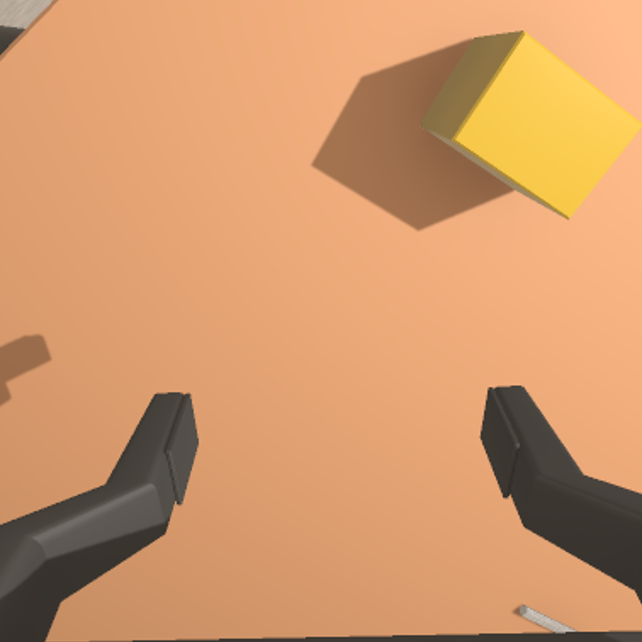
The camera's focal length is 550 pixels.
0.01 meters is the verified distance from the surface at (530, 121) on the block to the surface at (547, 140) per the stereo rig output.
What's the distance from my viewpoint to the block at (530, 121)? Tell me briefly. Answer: Depth: 0.202 meters.
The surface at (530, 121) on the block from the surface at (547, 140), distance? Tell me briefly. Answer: No need to estimate: it's 0.01 meters.
